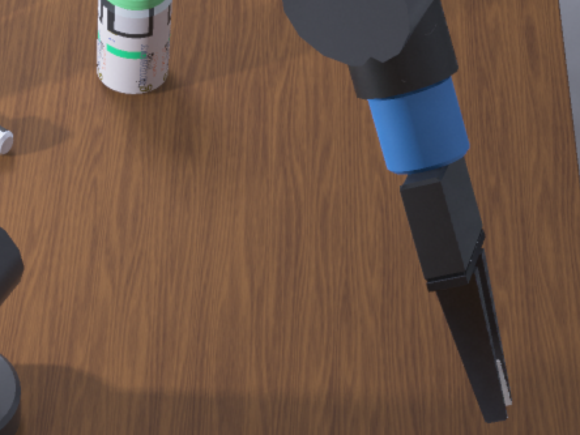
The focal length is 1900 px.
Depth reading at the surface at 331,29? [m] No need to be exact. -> 1.09 meters
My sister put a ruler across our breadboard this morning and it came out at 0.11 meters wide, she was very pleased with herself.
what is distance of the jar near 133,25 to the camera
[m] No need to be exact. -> 1.67 meters
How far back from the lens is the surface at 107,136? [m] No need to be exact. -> 1.7 meters
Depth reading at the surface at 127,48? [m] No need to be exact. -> 1.69 meters
